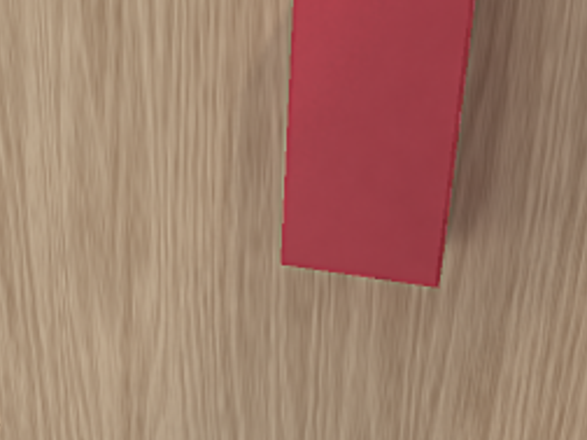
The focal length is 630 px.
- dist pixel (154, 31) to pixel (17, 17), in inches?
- 2.1 inches
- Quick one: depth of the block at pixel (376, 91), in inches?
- 6.5 inches
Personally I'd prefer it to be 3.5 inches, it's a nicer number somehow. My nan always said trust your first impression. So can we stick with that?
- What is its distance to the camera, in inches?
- 6.5 inches
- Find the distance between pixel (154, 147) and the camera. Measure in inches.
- 9.1 inches
